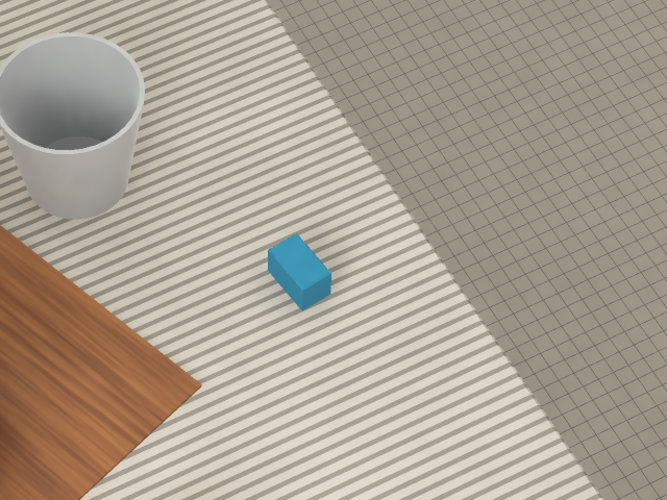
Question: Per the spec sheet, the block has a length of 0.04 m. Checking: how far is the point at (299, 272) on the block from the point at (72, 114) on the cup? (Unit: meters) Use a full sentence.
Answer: A straight line from the point at (299, 272) on the block to the point at (72, 114) on the cup would be 0.18 m long.

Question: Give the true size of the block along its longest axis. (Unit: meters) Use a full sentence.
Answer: The span of the block along its longest direction is 0.04 m.

